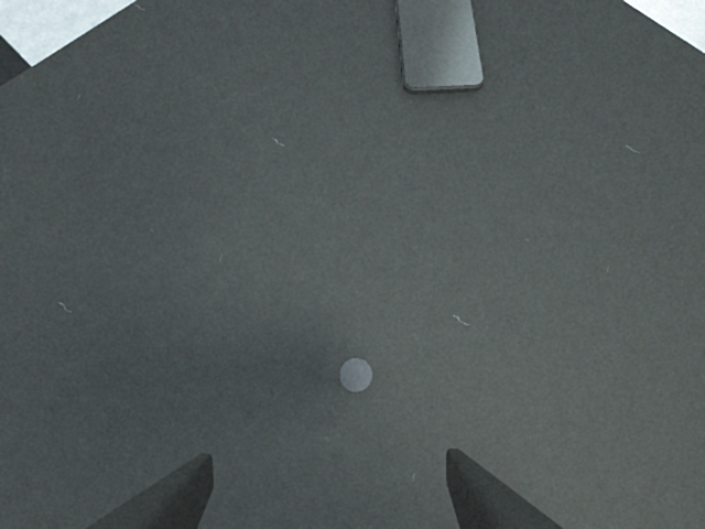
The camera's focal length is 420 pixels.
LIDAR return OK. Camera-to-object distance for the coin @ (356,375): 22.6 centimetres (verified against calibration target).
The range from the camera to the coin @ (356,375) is 22.6 centimetres.
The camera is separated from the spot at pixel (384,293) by 24.1 centimetres.
